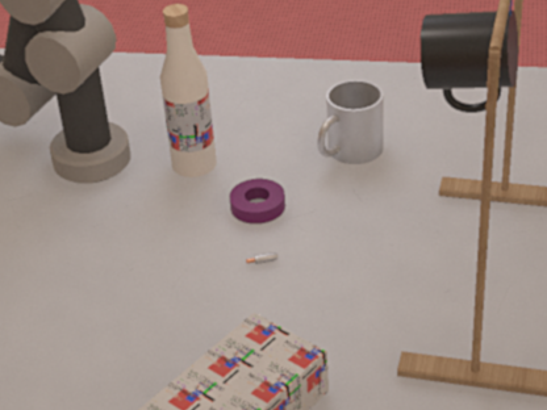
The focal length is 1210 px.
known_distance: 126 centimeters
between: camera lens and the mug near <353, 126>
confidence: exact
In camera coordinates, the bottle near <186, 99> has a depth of 123 centimeters.
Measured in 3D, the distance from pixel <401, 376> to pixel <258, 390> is 14 centimeters.
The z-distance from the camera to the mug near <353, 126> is 126 centimeters.
